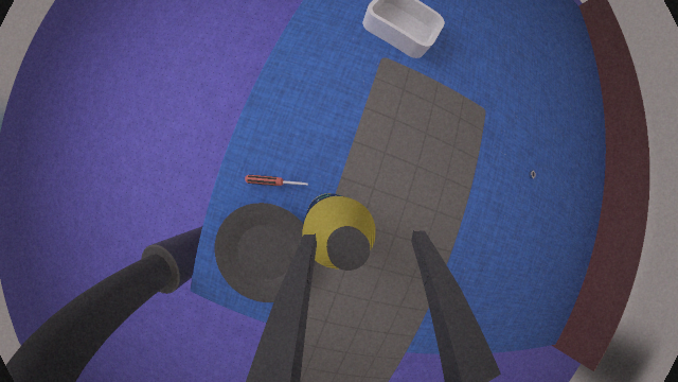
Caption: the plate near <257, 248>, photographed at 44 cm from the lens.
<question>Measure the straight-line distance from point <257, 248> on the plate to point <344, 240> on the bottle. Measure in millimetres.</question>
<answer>approx. 296 millimetres</answer>
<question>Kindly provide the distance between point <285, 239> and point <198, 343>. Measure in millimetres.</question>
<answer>approx. 1529 millimetres</answer>
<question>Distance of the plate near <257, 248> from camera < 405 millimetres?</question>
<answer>no</answer>
